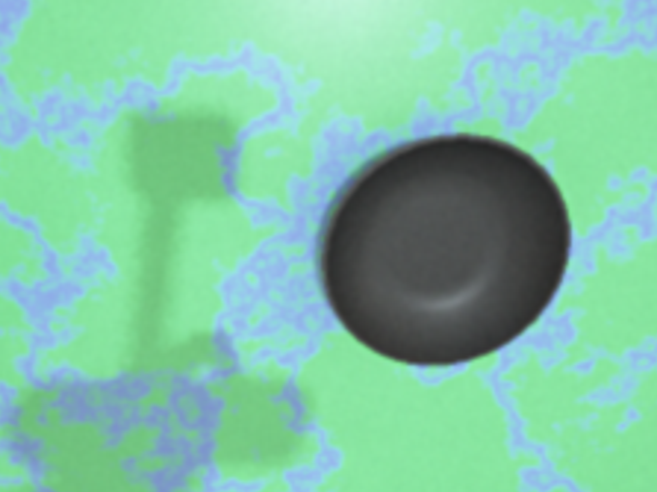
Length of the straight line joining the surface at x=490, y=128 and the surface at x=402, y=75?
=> 61 millimeters
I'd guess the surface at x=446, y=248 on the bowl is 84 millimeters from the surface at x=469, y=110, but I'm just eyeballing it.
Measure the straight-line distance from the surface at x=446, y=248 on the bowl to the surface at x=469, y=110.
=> 83 millimeters
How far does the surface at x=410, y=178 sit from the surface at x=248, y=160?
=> 96 millimeters
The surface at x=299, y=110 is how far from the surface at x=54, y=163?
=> 146 millimeters
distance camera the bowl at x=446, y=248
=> 378 millimeters
